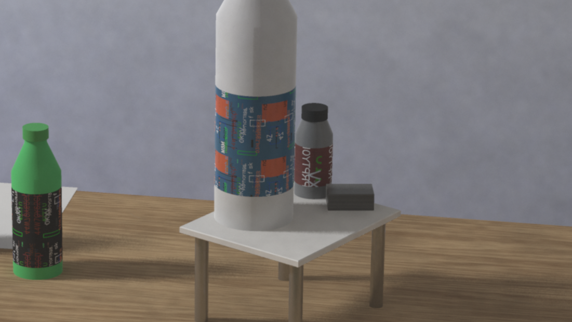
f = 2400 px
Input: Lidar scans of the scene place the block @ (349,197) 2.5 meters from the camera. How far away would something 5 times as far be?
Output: 12.5 meters.
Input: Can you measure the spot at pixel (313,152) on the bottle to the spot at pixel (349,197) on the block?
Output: 0.06 meters.
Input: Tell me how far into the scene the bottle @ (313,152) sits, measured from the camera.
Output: 2.52 meters.
